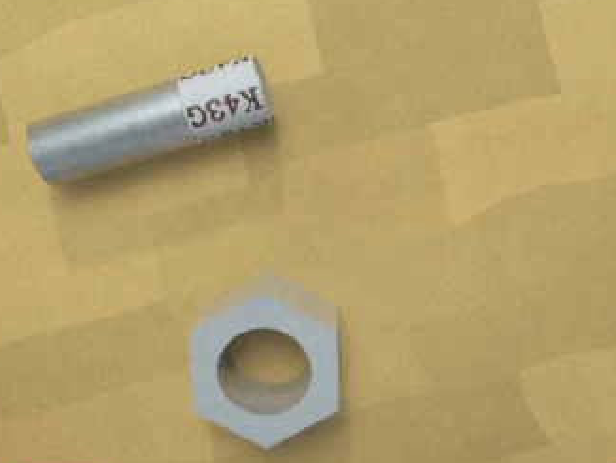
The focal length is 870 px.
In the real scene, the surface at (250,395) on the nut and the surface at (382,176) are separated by 5.9cm, point to point.
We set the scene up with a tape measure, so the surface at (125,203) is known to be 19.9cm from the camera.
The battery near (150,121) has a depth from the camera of 18cm.
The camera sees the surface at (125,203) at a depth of 19.9cm.
